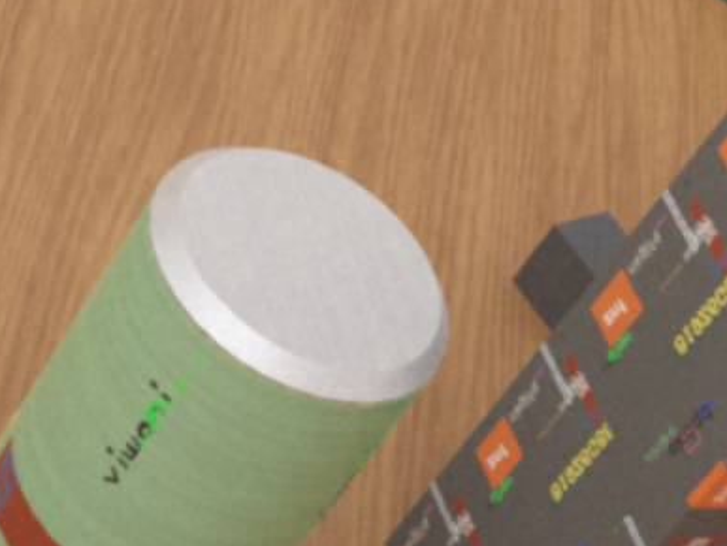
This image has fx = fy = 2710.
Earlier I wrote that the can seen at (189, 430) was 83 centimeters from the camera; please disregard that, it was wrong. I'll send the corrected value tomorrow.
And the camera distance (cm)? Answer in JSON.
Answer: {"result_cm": 52.3}
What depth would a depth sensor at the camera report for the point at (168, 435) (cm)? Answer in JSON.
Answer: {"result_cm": 52.5}
